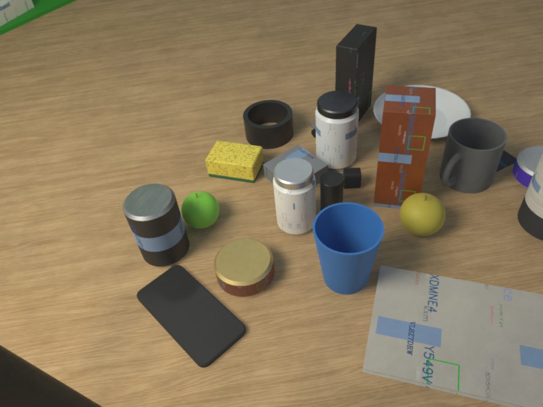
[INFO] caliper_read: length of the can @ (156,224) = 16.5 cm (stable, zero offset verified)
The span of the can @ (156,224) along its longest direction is 16.5 cm.
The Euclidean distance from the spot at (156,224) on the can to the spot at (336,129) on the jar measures 43.2 cm.
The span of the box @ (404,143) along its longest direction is 25.5 cm.
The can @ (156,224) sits 86.3 cm from the camera.
